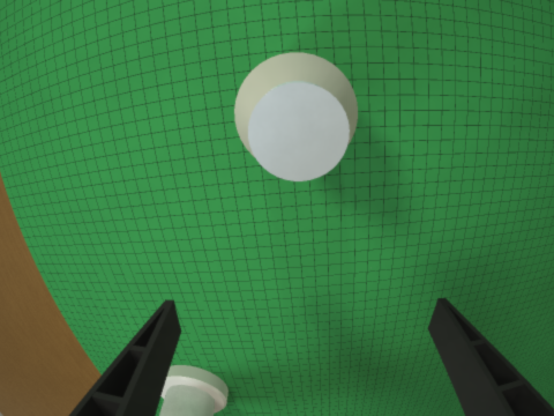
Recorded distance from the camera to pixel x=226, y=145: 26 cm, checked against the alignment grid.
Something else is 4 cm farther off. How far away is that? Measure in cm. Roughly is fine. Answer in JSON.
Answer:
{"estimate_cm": 30}
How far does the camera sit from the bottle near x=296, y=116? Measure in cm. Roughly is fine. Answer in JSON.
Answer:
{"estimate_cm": 10}
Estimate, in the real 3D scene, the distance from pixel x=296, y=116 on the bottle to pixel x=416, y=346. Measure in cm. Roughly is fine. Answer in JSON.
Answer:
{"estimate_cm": 37}
